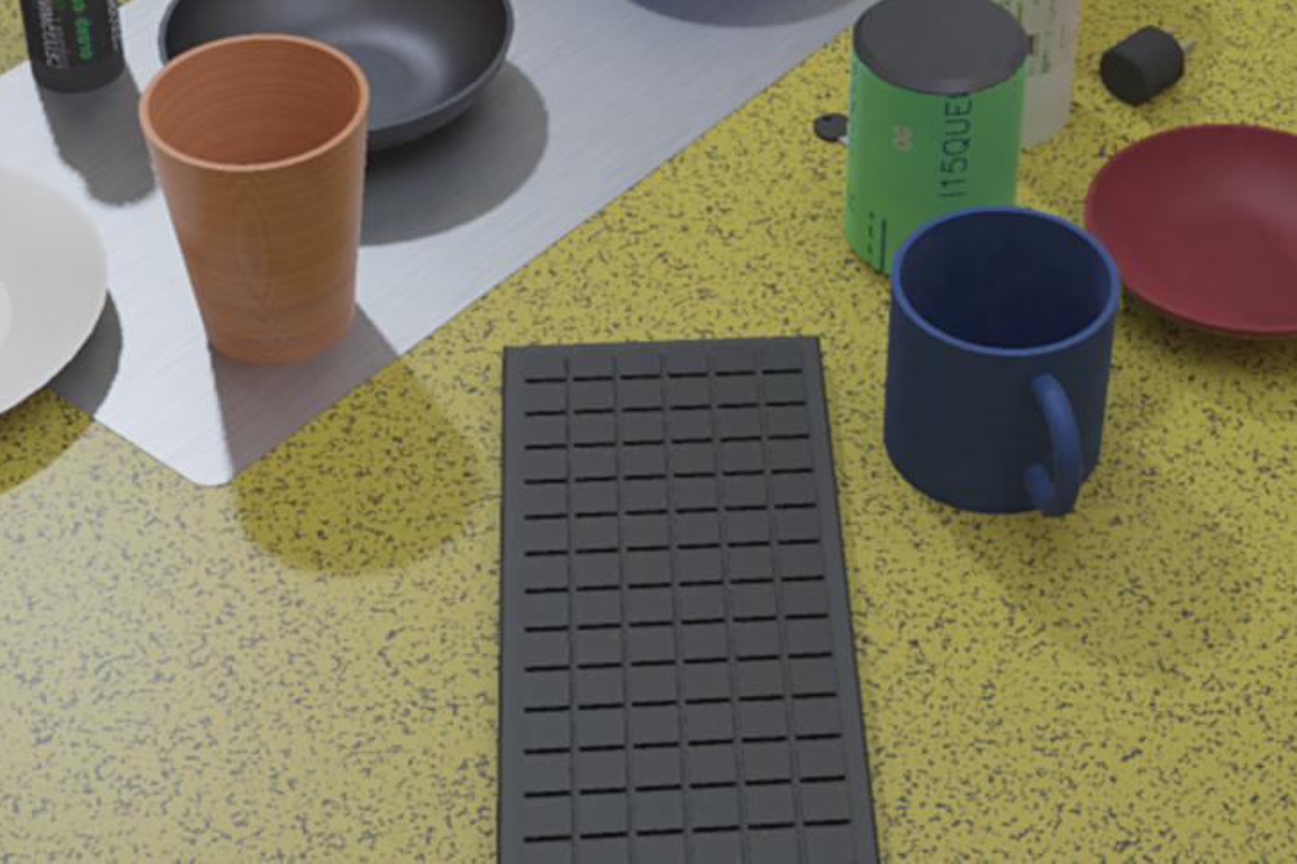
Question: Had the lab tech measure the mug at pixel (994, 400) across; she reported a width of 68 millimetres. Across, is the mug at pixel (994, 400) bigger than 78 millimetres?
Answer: no

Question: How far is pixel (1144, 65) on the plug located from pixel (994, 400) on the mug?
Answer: ~221 millimetres

